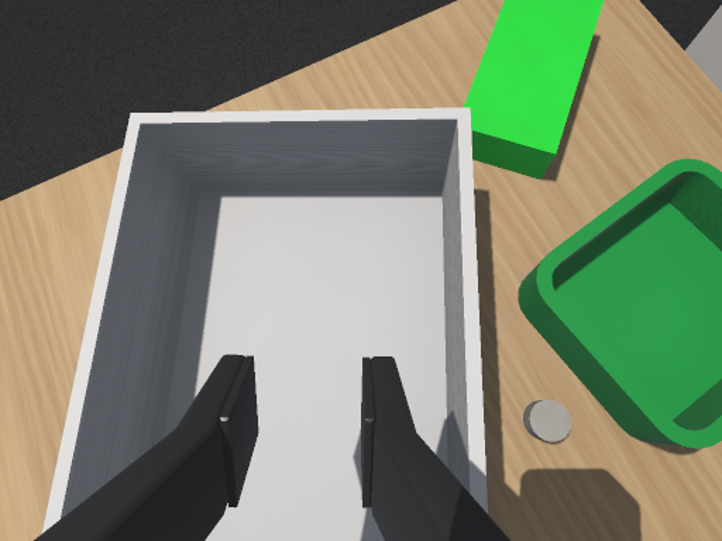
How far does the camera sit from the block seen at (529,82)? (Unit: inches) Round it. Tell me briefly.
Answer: Close to 9 inches.
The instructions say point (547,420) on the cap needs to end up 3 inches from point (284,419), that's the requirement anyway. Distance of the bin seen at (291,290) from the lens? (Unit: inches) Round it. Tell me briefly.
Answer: Looks like 9 inches.
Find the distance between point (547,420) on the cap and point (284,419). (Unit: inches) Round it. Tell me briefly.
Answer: Somewhere around 5 inches.
